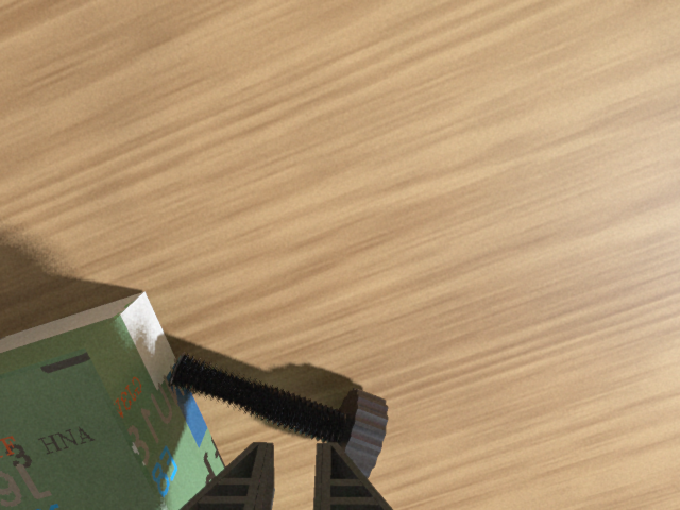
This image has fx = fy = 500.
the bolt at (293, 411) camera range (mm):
131
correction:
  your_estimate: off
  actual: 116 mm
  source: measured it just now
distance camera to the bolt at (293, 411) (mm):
116
